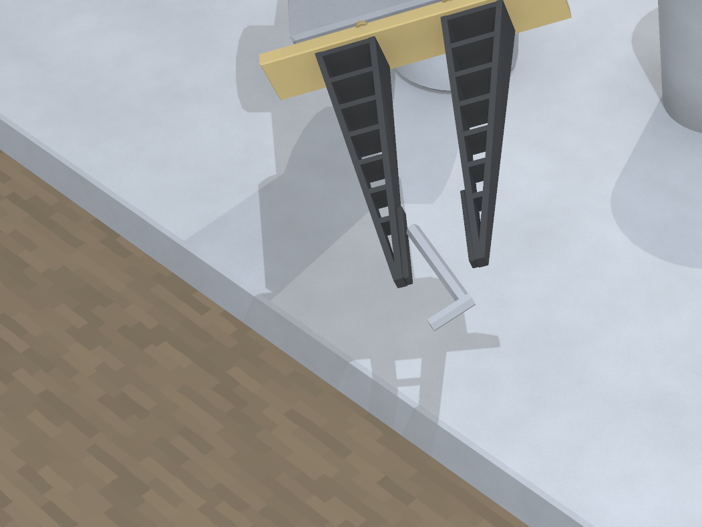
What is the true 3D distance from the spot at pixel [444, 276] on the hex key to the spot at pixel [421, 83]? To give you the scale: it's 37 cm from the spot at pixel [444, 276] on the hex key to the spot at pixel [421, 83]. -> 37 cm
